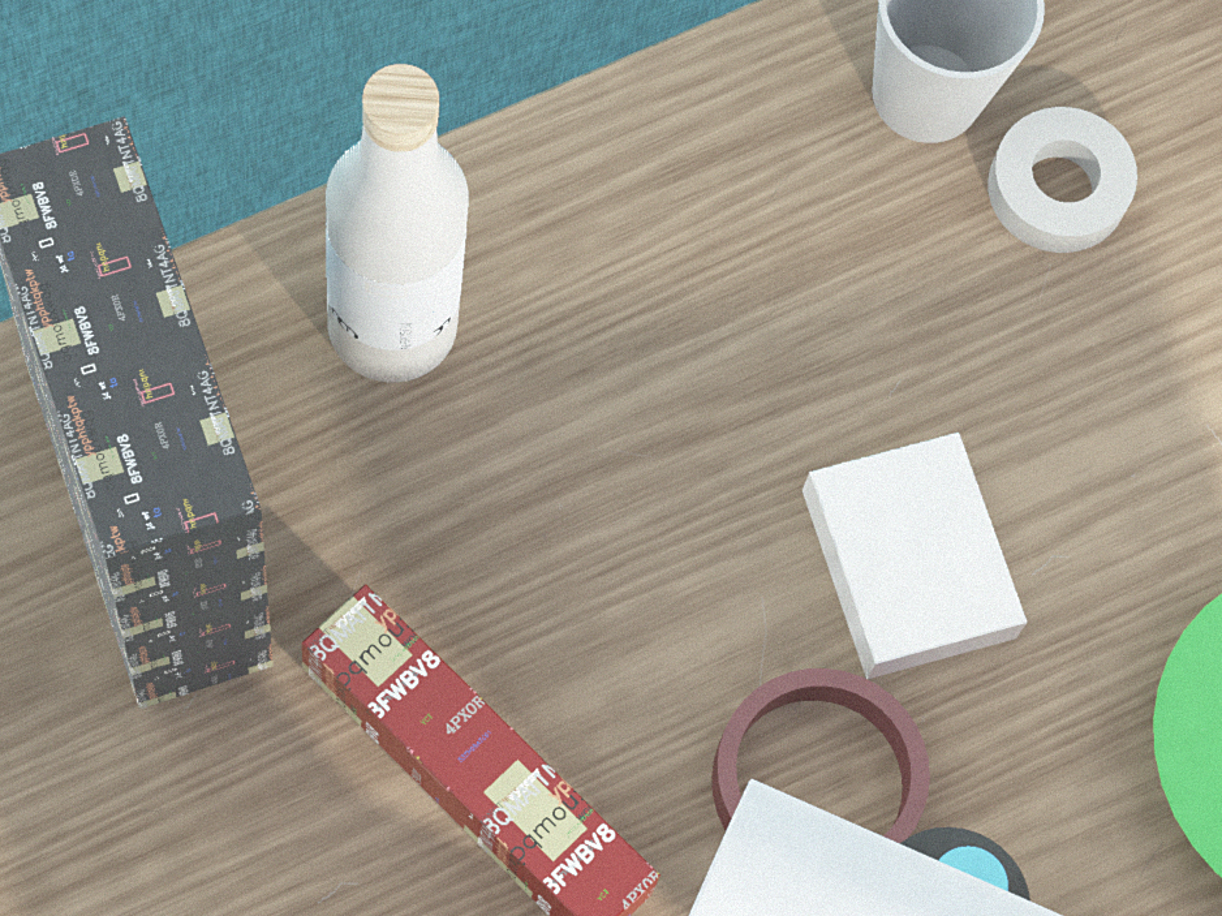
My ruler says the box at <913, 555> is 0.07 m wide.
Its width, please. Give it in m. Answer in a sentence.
Edge to edge, the box at <913, 555> spans 0.07 m.
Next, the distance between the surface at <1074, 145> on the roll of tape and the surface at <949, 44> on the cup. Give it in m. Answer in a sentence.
In the real scene, the surface at <1074, 145> on the roll of tape and the surface at <949, 44> on the cup are separated by 0.07 m, point to point.
